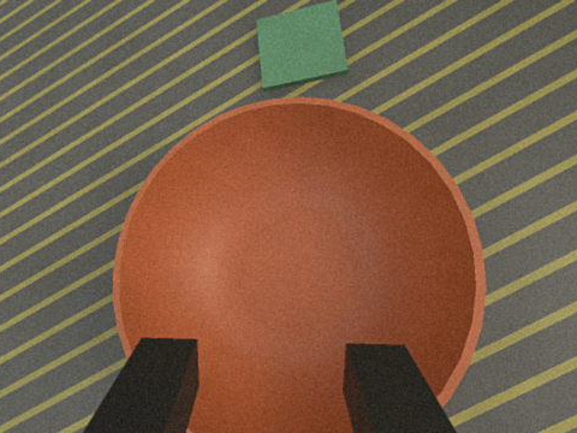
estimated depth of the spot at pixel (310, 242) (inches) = 7.4
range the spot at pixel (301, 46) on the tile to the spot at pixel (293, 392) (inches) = 7.3
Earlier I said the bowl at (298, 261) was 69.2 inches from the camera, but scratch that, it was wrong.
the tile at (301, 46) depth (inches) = 8.6
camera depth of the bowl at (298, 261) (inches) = 7.3
